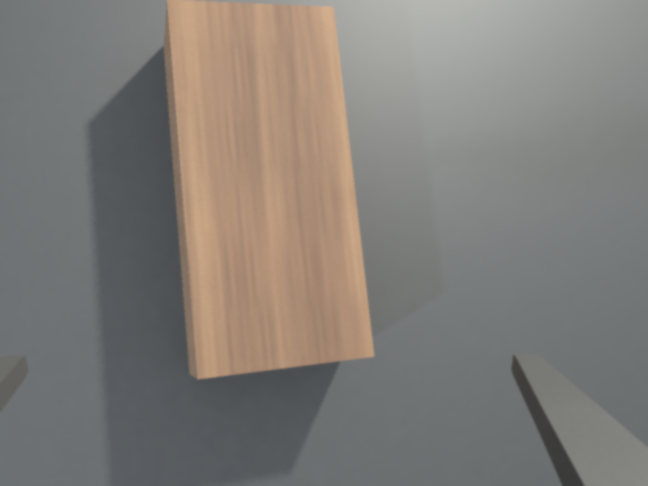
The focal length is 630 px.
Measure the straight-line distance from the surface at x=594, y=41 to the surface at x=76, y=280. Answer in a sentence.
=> They're about 24.1 centimeters apart.
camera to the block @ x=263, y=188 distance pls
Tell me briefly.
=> Maybe 19.7 centimeters.
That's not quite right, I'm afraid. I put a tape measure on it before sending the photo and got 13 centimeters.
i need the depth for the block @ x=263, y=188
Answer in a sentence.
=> You said it's 13 centimeters.
